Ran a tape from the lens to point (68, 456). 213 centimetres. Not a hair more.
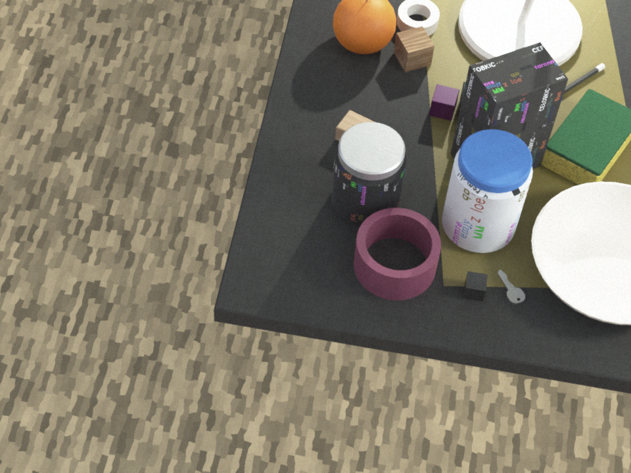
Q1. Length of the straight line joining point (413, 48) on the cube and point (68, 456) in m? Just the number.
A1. 1.01

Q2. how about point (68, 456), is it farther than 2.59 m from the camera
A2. no

